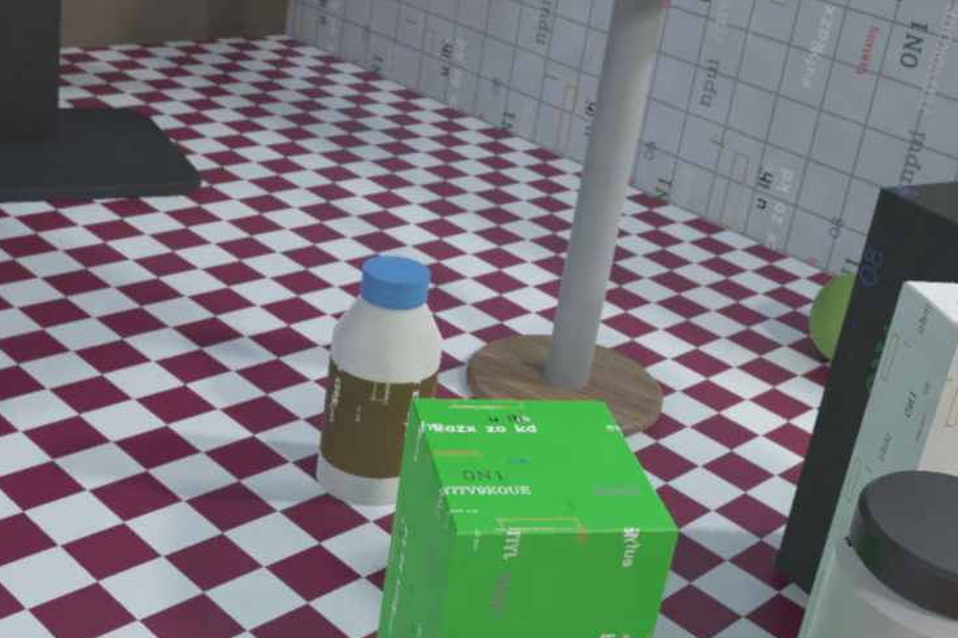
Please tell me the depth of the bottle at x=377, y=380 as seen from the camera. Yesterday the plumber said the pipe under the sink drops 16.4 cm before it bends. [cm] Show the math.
Physical size ≈ 4.9 cm
Edge pixels: (327, 374), (435, 387)
Size in pixels = √((435 − 327)² + (387 − 374)²) = 109 px
Focal length ≈ 1300 px
Depth = focal length × physical size ÷ size in pixels = 1300 × 4.9 ÷ 109 = 58.4 cm
